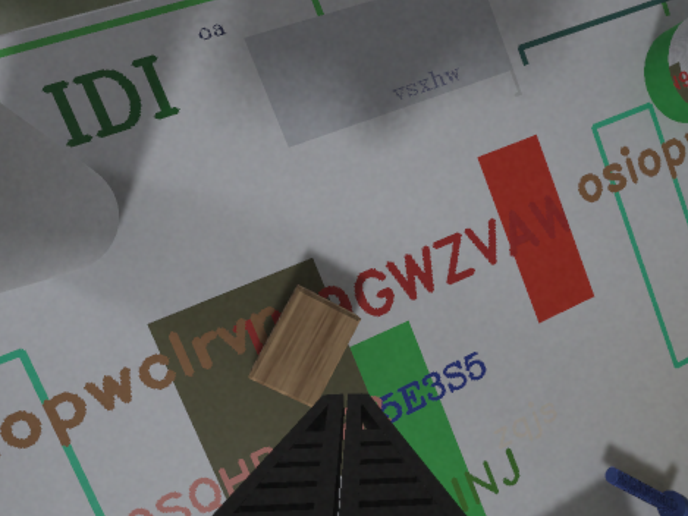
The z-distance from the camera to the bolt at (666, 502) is 20.3 centimeters.
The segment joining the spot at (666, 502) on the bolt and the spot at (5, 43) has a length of 35 centimeters.
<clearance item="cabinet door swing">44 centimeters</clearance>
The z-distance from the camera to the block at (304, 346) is 17.8 centimeters.
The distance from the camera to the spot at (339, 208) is 19.5 centimeters.
